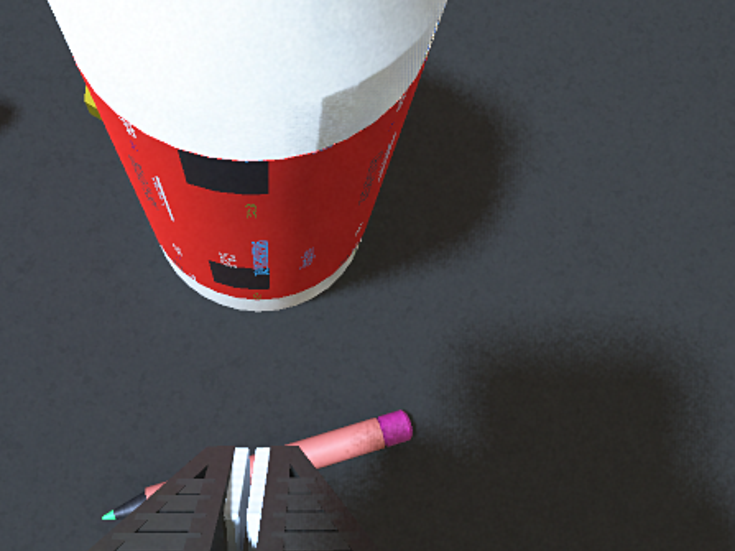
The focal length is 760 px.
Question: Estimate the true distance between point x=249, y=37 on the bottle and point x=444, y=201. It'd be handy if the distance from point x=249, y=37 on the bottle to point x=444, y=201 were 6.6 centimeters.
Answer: 15.1 centimeters

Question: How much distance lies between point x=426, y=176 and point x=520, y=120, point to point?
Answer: 3.8 centimeters

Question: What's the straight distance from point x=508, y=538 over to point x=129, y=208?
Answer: 14.5 centimeters

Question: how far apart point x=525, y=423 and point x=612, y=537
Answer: 3.7 centimeters

